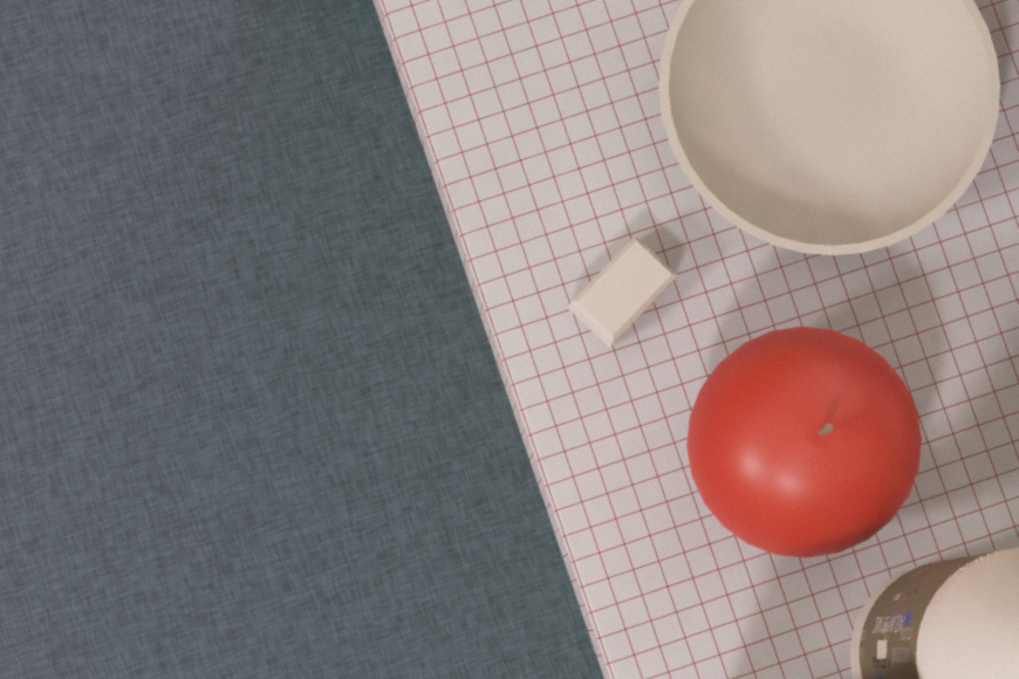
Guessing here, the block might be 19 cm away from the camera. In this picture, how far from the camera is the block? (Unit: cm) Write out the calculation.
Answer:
Real size ≈ 3.0 cm
Opposite edges: (588, 326), (656, 256)
Size in the image = √((656 - 588)² + (326 - 256)²) = 98 px
Focal length ≈ 2160 px
Distance from the camera = focal length × real size / size in the image = 2160 × 3.0 / 98 = 66.1 cm
